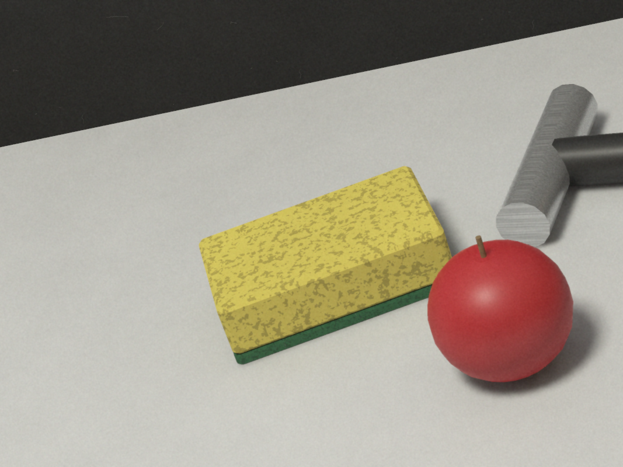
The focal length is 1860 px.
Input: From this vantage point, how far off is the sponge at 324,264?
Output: approx. 88.1 centimeters
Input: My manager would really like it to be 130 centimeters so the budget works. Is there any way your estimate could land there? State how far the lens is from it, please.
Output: approx. 88.1 centimeters
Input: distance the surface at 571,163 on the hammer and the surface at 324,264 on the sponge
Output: approx. 13.7 centimeters
